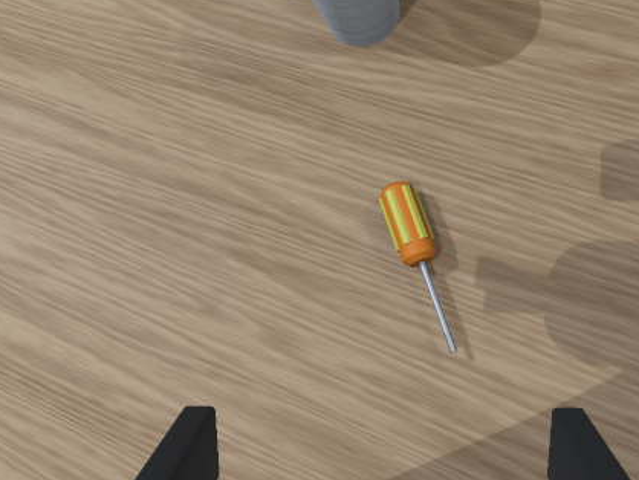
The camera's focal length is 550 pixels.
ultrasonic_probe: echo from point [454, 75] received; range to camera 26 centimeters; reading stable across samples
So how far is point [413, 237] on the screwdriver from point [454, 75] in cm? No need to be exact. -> Roughly 9 centimeters
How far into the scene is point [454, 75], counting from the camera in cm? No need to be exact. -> 26 centimeters
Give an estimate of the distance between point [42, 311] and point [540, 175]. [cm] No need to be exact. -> Roughly 24 centimeters
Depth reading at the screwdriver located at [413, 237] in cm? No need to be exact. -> Roughly 23 centimeters
